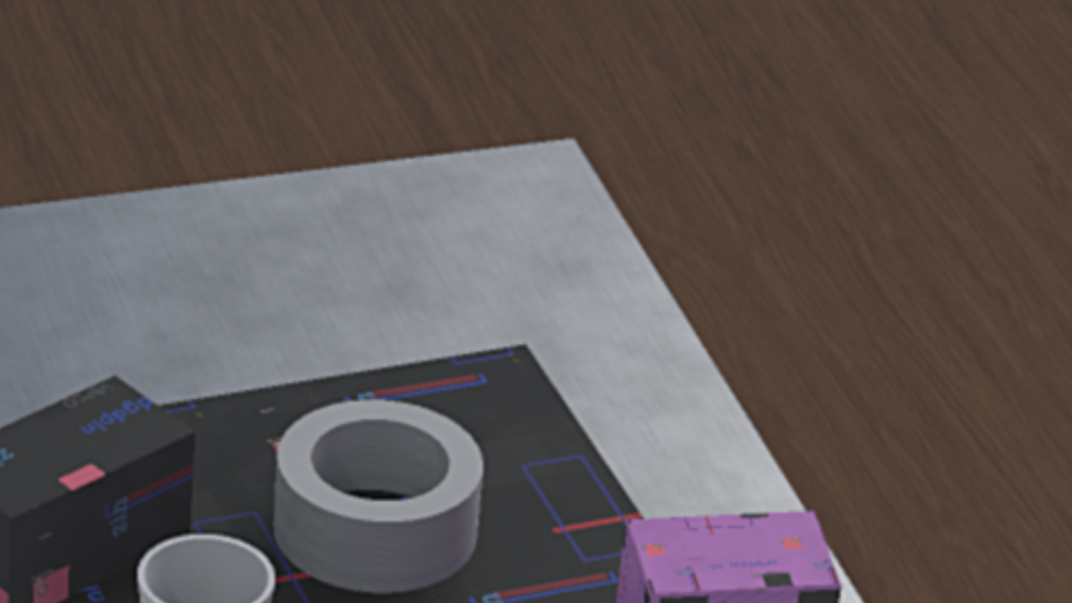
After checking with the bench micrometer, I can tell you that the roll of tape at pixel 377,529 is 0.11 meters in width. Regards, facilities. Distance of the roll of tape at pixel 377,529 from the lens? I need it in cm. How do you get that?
True size = 11.0 cm (as stated)
Edge pixels: (275, 496), (479, 496)
Size in pixels = 479 − 275 = 204 px
Focal length ≈ 4960 px
Depth = focal length × true size ÷ size in pixels = 4960 × 11.0 ÷ 204 = 267.5 cm
